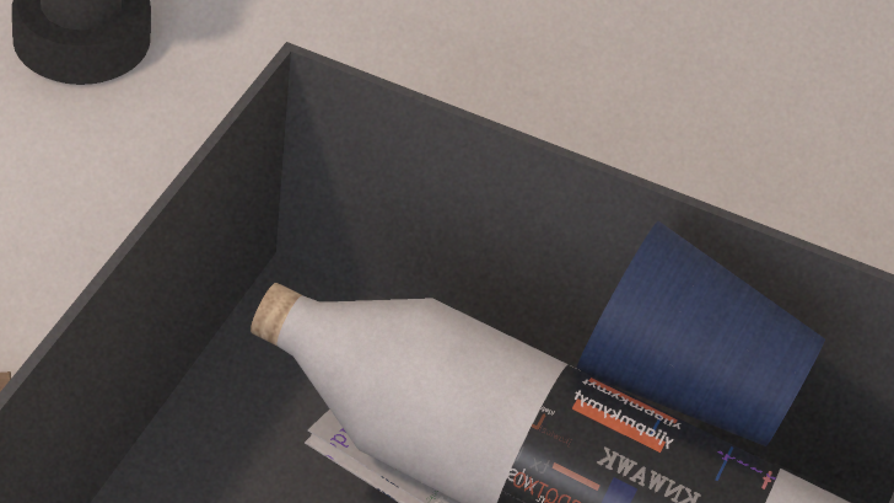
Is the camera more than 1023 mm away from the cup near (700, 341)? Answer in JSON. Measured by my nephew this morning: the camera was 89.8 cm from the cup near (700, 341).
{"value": false}
